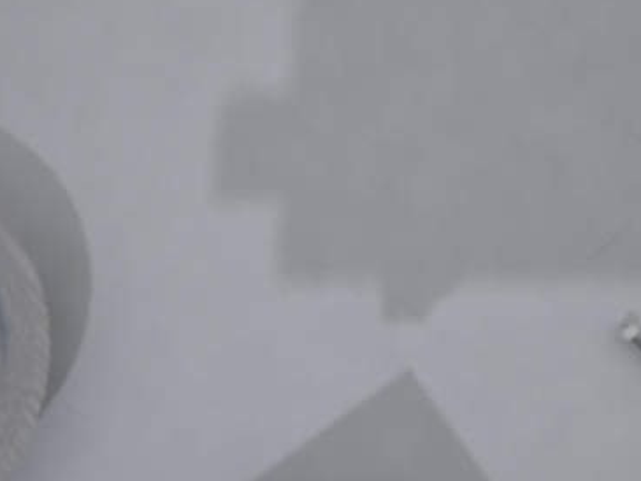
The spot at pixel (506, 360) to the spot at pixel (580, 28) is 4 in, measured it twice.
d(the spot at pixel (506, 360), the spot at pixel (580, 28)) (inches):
4
